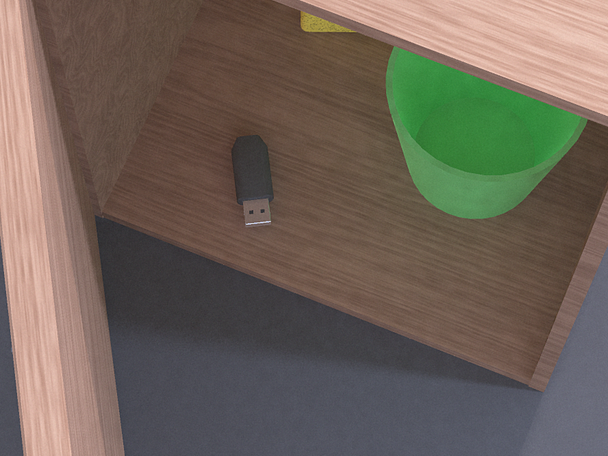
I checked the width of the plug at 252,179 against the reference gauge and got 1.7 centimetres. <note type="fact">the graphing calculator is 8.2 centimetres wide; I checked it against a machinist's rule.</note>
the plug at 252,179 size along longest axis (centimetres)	4.4
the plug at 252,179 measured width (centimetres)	1.7
